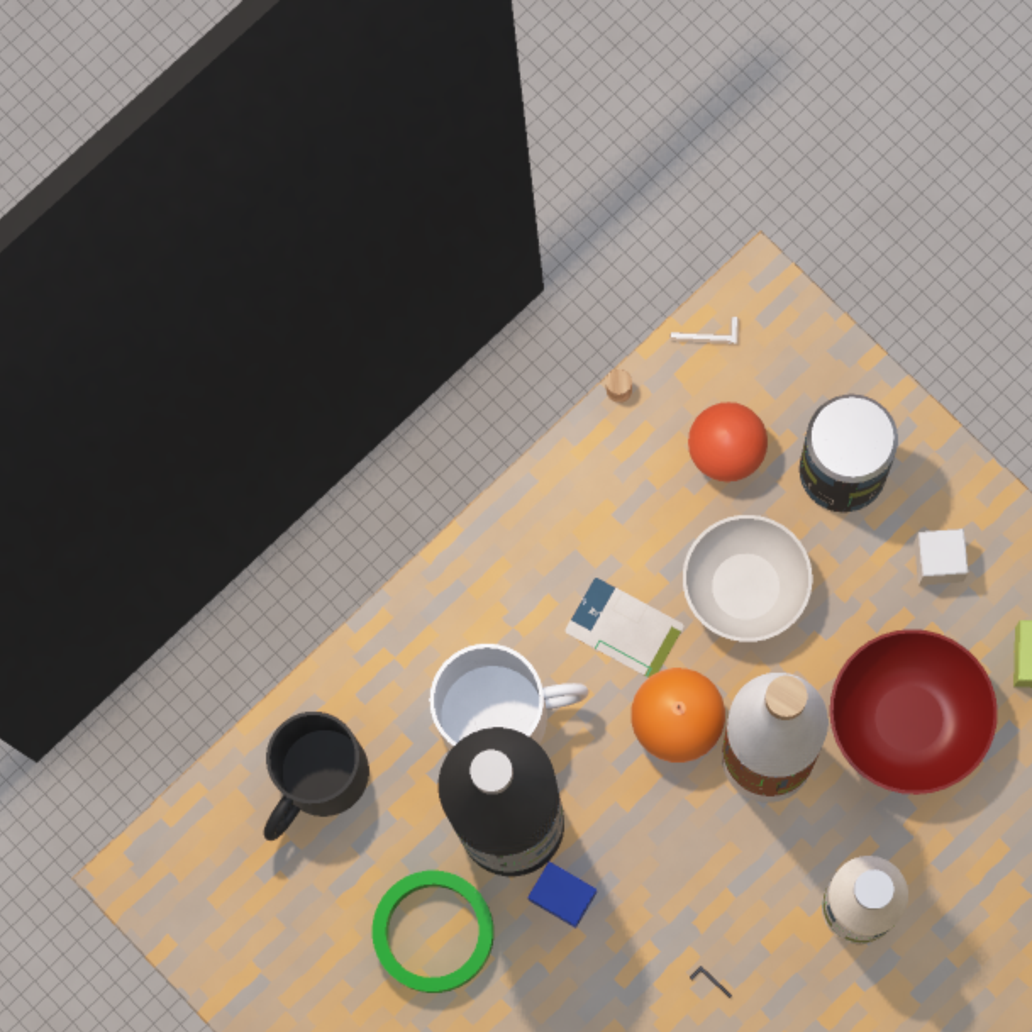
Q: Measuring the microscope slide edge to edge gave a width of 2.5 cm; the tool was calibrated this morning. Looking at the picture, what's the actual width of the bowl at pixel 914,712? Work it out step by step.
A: Depth ≈ 221.9 cm
Edges: (854, 653), (972, 770)
Apparent size = √((972 - 854)² + (770 - 653)²) = 166 px
Focal length ≈ 2700 px
Physical size = depth × apparent size / focal length = 221.9 × 166 / 2700 = 13.6 cm
